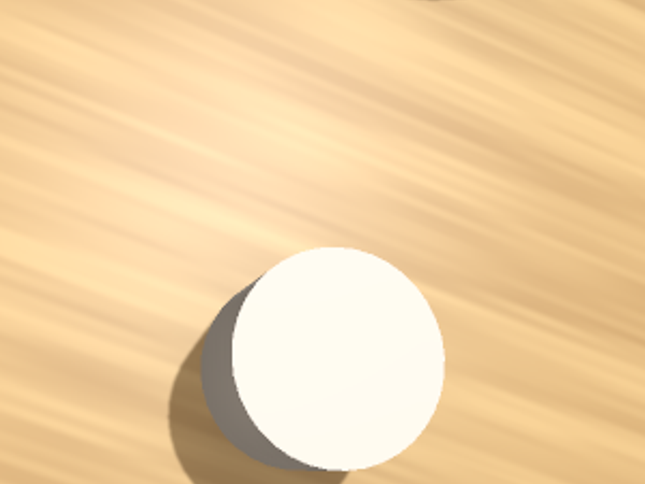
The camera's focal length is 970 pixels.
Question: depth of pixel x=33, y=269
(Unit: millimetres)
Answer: Looks like 164 millimeters.

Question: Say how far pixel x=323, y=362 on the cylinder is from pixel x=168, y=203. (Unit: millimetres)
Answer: roughly 44 millimeters

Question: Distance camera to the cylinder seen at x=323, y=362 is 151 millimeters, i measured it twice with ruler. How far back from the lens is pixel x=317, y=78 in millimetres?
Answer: Depth: 188 millimeters.

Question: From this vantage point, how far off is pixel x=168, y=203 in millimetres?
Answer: The camera is 173 millimeters from pixel x=168, y=203.

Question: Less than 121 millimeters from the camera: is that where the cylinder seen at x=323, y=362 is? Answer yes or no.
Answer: No

